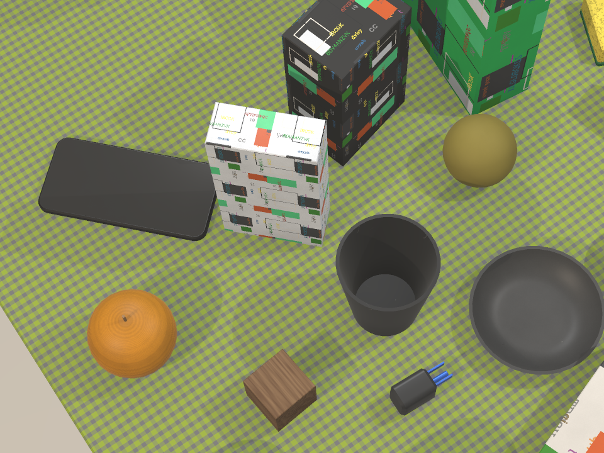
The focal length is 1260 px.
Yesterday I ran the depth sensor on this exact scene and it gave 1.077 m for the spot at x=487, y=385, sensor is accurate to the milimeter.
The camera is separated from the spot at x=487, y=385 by 1.077 m.
